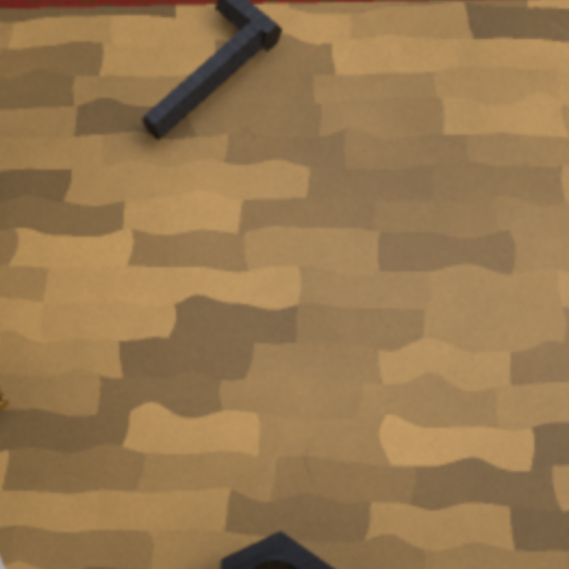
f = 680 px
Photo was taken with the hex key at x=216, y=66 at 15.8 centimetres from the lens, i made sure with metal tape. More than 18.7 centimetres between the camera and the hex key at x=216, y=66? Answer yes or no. No.
